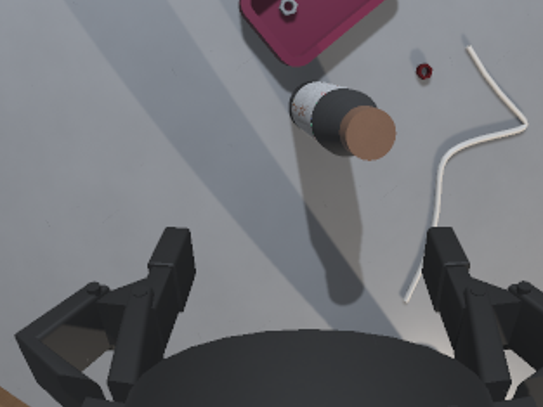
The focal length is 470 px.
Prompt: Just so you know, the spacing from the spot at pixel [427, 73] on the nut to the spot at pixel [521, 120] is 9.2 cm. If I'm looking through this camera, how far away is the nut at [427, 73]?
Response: 30 cm

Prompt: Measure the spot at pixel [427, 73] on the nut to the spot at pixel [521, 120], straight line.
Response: 9.2 cm

